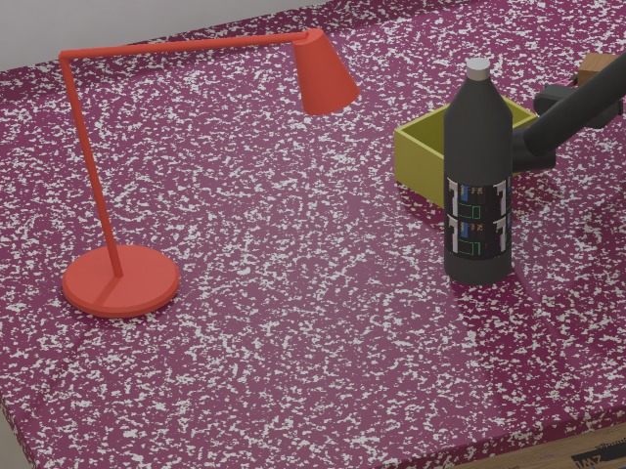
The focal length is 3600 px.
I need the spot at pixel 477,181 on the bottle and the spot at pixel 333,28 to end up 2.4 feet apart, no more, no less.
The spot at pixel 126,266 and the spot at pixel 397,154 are 1.4 feet apart.
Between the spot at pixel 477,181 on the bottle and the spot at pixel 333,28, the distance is 2.3 feet.
